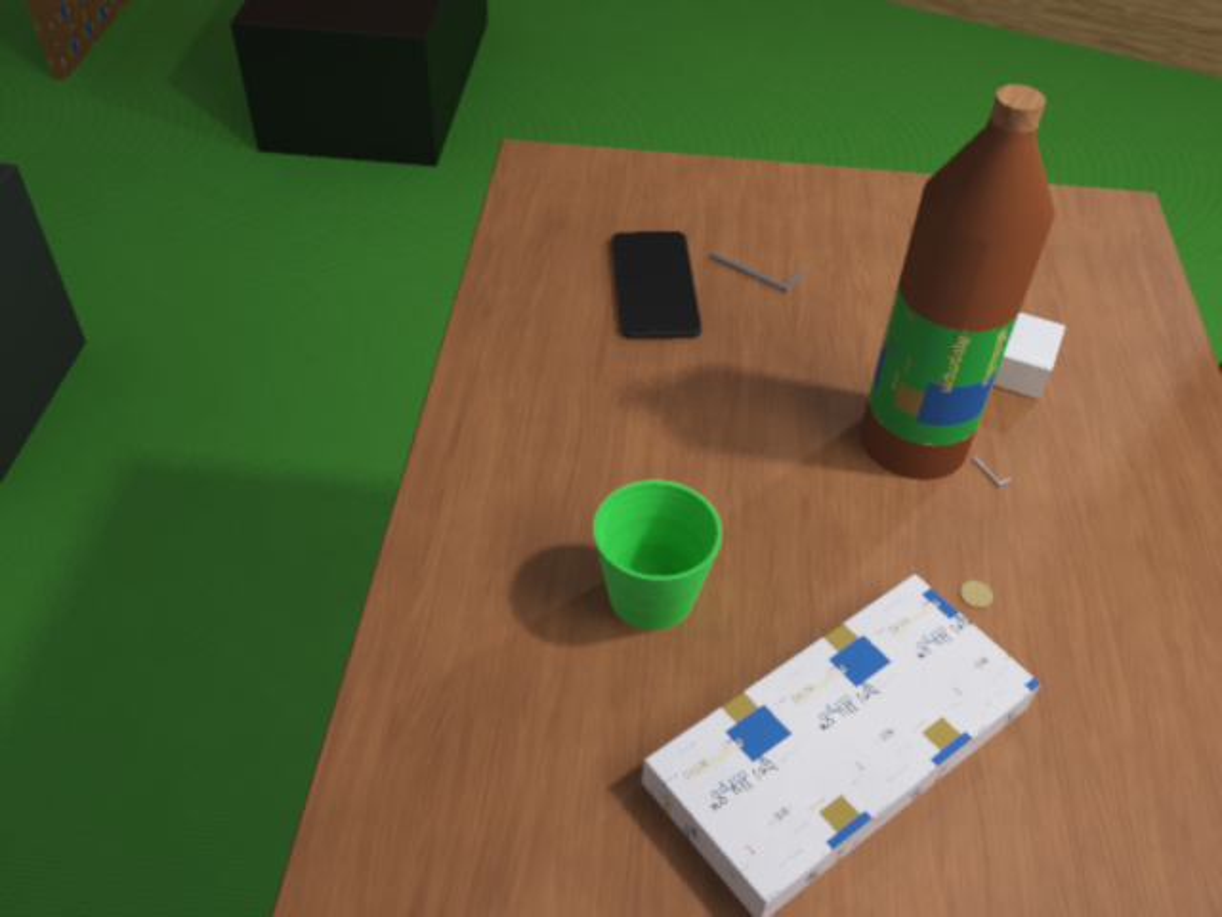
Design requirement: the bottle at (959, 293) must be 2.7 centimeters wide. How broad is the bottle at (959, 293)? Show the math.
Distance from the camera ≈ 82.4 cm
Opposite edges: (905, 260), (1022, 302)
Size in the image = sqrt((1022 - 905)^2 + (302 - 260)^2) = 124 px
Focal length ≈ 1190 px
True size = distance from the camera * size in the image / focal length = 82.4 * 124 / 1190 = 8.6 cm
